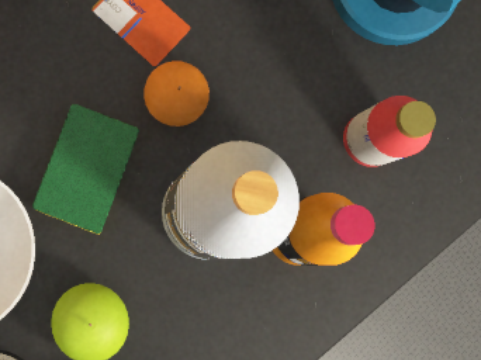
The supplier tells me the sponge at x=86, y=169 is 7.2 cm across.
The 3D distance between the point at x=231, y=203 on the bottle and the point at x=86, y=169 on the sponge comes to 30.8 cm.
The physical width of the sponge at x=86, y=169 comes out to 7.2 cm.
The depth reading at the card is 122.8 cm.
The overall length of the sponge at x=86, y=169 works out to 11.5 cm.
